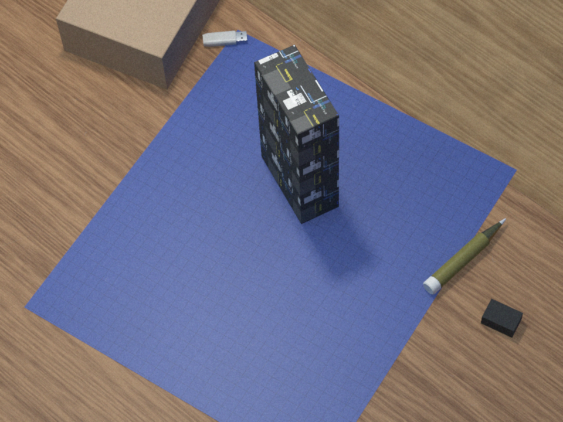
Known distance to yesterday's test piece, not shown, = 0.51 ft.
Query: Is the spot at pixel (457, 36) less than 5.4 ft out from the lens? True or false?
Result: false
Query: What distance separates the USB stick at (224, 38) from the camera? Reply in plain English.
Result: I'd say 5.6 ft.
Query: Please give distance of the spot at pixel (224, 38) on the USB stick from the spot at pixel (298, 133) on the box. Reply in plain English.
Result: Somewhere around 1 ft.
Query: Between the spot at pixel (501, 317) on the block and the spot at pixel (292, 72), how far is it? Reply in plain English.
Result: The distance is about 1 ft.
